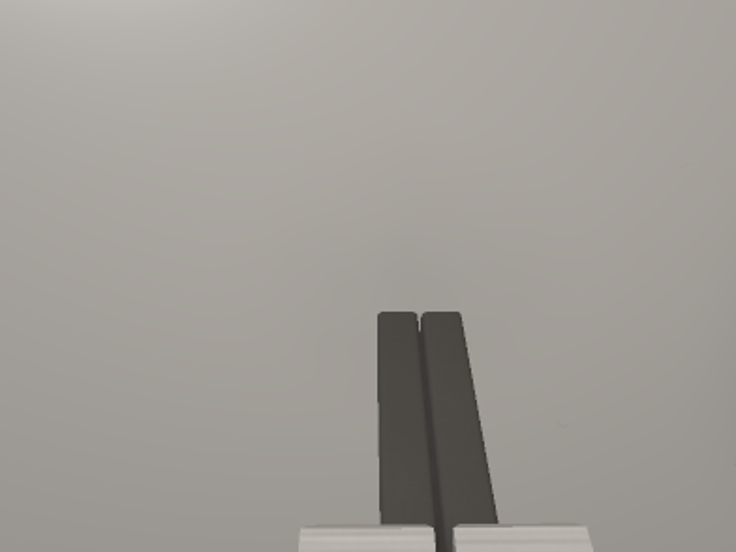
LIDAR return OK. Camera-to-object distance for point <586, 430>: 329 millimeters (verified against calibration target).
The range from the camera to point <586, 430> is 329 millimeters.
